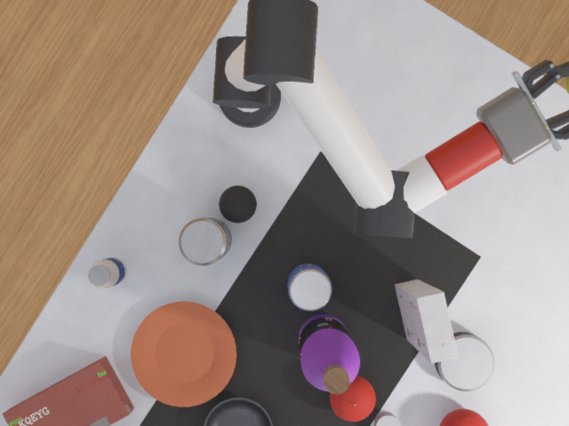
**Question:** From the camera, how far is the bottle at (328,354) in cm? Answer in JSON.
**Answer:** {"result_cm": 94.5}

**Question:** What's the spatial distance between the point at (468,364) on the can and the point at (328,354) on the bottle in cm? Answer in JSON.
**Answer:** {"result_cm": 29.9}

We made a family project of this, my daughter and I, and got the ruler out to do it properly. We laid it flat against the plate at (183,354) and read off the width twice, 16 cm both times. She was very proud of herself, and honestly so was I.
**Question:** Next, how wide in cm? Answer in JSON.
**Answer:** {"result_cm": 16}

